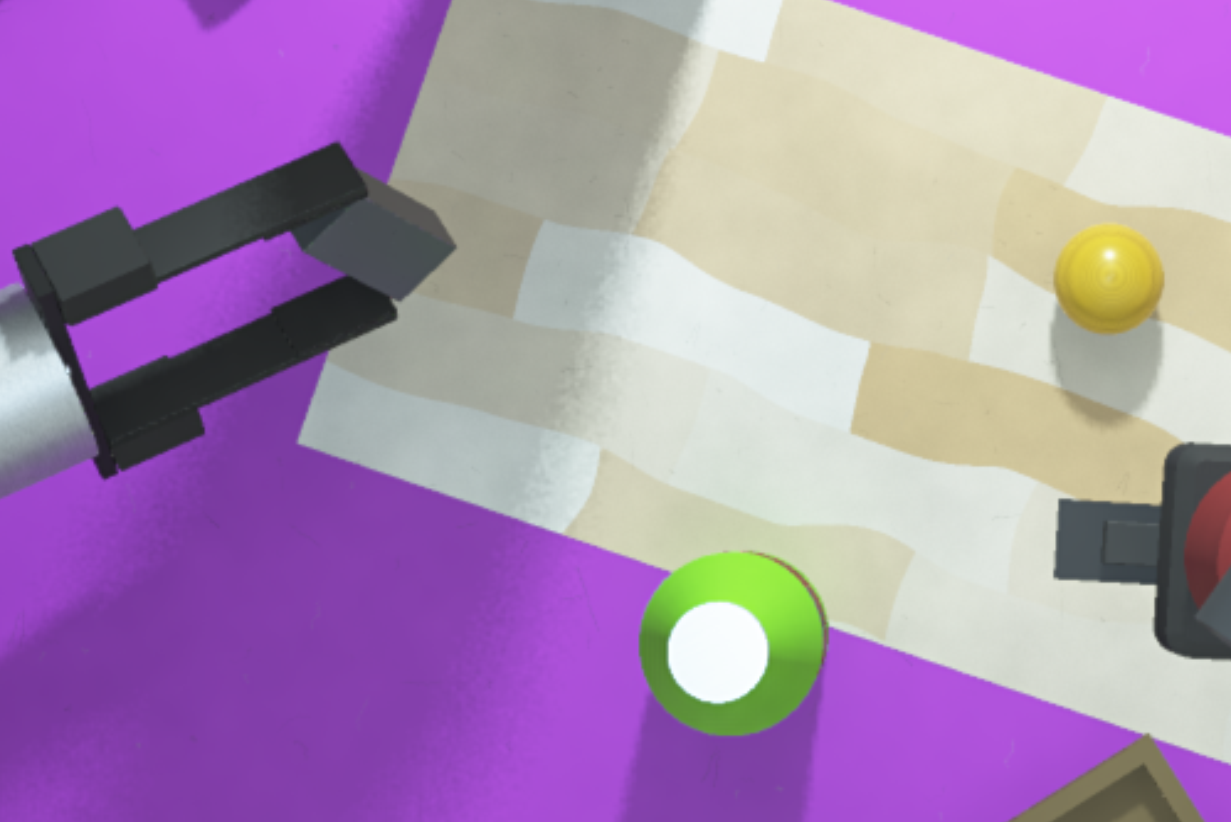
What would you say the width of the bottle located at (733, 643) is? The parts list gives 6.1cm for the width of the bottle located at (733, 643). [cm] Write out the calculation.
Physical span ≈ 6.1 cm (given)
There's nothing to calculate: the width is 6.1 cm.
